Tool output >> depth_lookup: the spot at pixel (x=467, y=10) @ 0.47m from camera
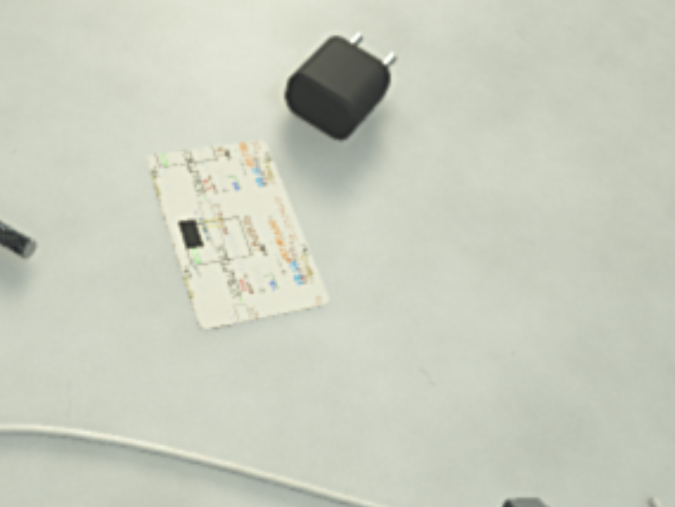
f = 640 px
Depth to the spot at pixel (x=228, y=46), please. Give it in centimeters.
39.5
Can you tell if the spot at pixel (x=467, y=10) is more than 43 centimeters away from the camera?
yes
